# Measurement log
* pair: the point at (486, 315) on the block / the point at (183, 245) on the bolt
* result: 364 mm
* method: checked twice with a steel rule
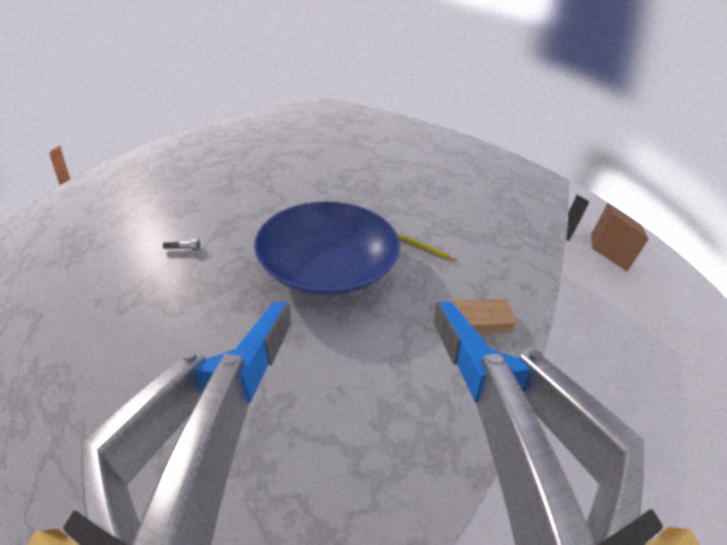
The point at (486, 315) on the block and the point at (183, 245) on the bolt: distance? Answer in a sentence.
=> It comes to 364 mm.
